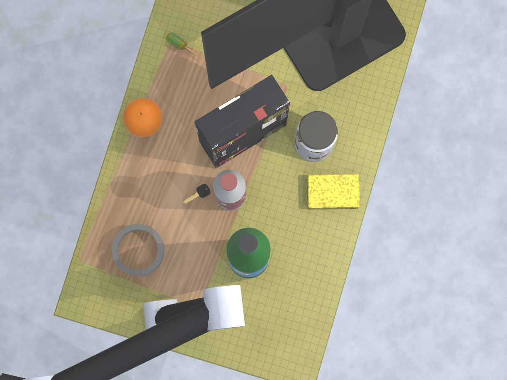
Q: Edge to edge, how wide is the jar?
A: 7 cm
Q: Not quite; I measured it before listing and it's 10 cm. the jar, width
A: 10 cm
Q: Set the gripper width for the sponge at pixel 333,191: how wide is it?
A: 9 cm
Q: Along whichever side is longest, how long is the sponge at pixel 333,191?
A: 14 cm
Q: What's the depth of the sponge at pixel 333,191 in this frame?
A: 297 cm
